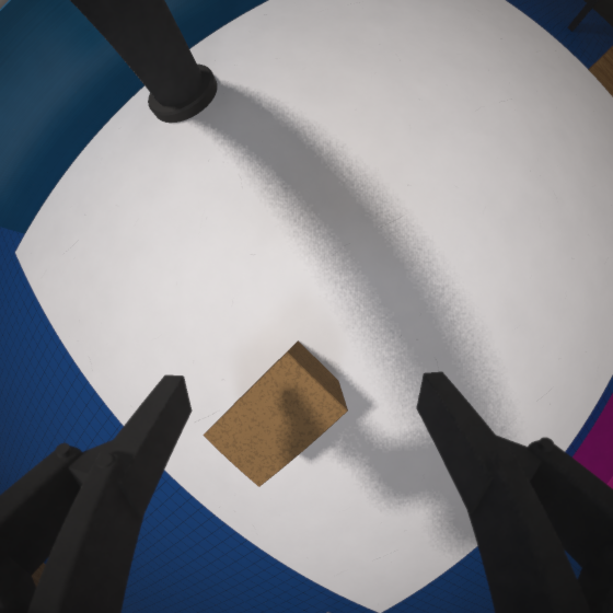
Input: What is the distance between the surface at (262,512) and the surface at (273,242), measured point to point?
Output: My estimate is 29.2 cm.
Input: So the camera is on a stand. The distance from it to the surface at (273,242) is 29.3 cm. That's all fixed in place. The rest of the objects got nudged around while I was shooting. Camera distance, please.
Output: The camera is 29.3 cm from the surface at (273,242).
